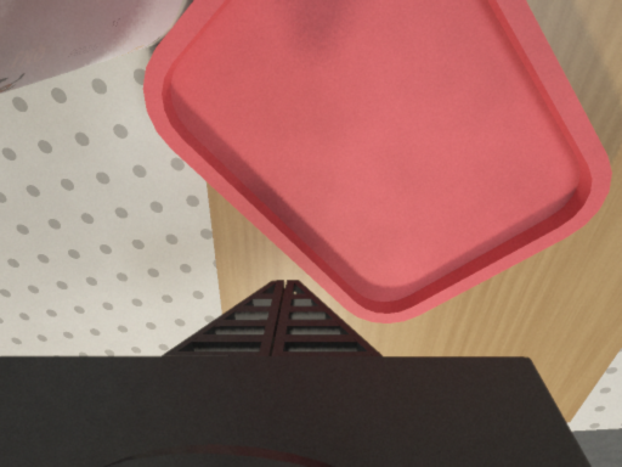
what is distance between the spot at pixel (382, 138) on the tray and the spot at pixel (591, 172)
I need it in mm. 82 mm
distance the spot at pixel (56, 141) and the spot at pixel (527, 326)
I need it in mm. 252 mm
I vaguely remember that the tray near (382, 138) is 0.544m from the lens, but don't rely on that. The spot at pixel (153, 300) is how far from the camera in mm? 220 mm
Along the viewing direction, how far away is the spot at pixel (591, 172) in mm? 150 mm
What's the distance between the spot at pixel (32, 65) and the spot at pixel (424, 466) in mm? 100 mm
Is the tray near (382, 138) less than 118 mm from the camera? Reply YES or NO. NO
